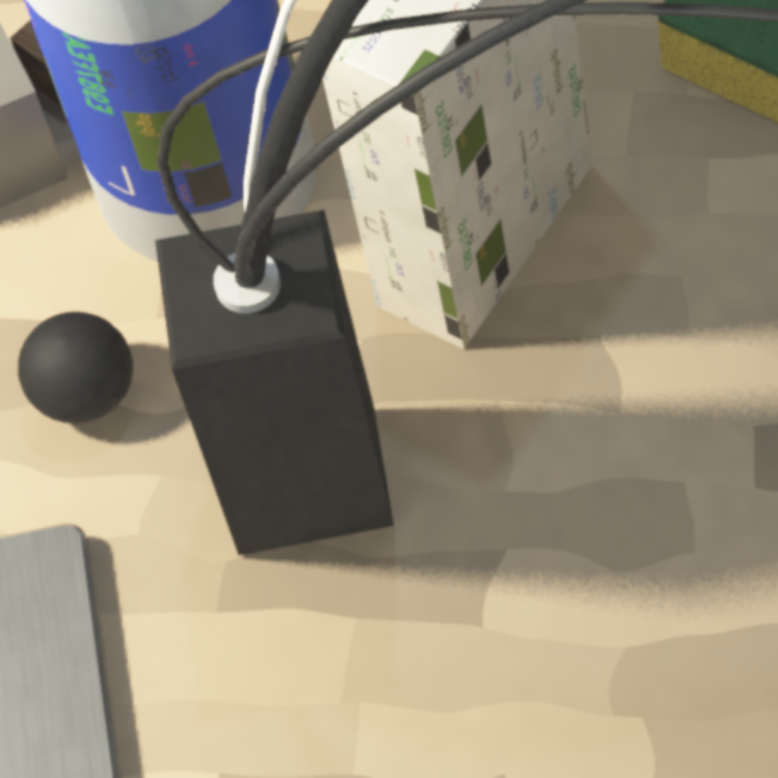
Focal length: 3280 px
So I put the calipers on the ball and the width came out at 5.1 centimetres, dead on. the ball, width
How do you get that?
Physical span = 5.1 cm (given)
No estimate is needed, so the answer is 5.1 cm.
